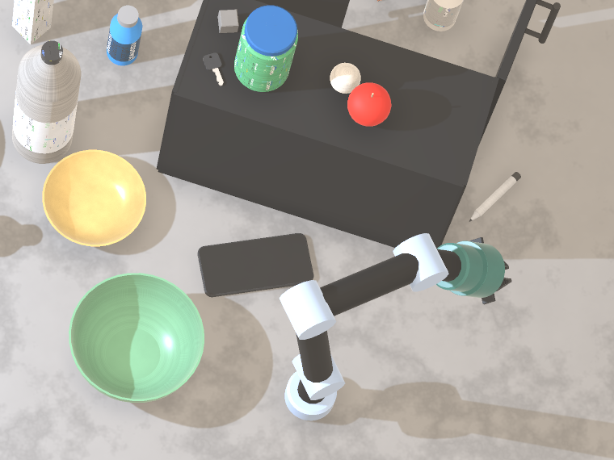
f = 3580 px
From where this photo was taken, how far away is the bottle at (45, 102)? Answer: About 16.4 ft.
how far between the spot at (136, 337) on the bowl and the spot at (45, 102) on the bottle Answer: My estimate is 1.2 ft.
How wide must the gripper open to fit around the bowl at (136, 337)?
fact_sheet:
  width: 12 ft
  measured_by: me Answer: About 0.6 ft, going by the photo. Is 12 ft a typo?
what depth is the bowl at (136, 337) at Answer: Around 16.8 ft.
